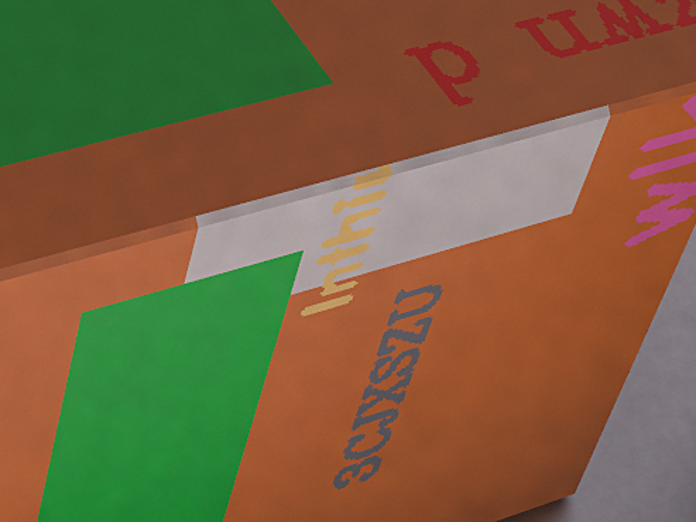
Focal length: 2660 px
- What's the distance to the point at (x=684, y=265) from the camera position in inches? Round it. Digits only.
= 14
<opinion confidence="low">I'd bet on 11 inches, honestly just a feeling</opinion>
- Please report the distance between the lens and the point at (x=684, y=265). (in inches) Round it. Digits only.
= 14
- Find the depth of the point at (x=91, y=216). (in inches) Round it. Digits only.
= 10
